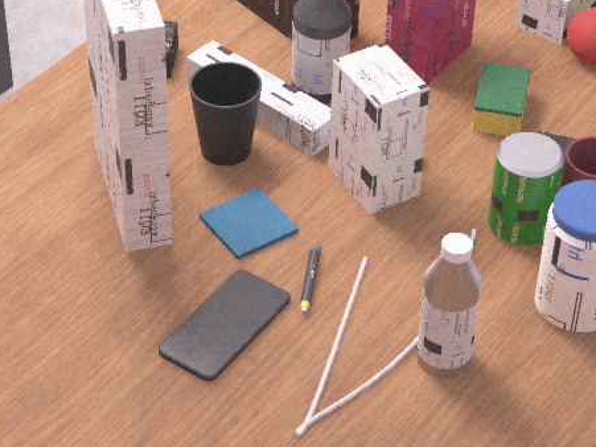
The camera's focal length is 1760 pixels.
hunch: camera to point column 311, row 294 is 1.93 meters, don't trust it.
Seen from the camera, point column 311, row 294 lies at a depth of 1.88 meters.
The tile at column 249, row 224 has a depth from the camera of 1.96 meters.
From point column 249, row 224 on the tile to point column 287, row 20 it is 0.35 meters.
